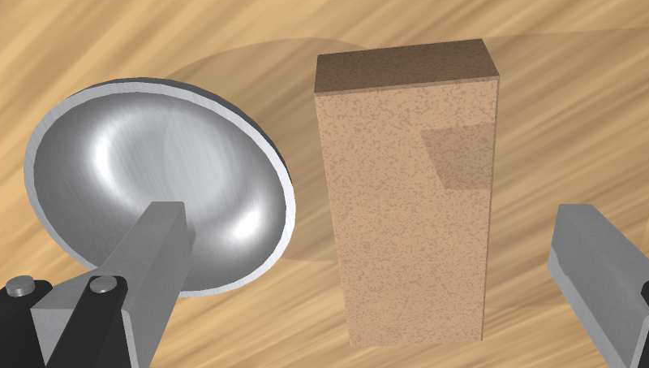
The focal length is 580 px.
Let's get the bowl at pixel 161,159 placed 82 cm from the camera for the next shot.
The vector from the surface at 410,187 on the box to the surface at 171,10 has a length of 8.7 cm.
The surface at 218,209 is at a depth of 20.7 cm.
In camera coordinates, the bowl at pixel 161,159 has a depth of 19.5 cm.
